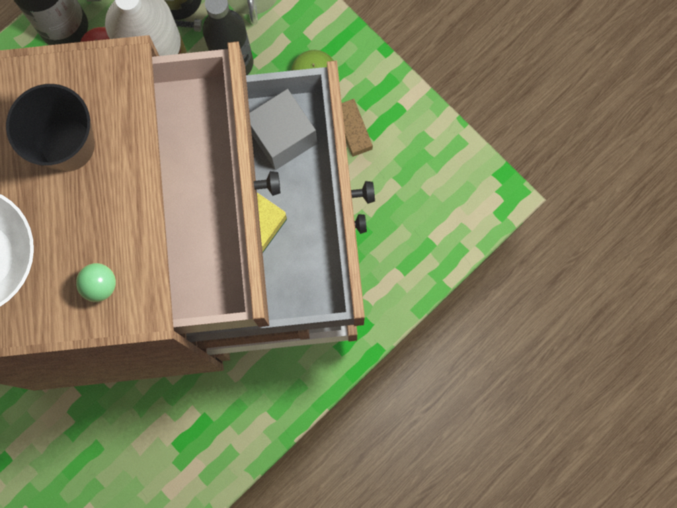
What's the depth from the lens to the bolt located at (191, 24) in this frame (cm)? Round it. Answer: 173
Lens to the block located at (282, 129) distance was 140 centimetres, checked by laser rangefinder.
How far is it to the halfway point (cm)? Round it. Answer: 70
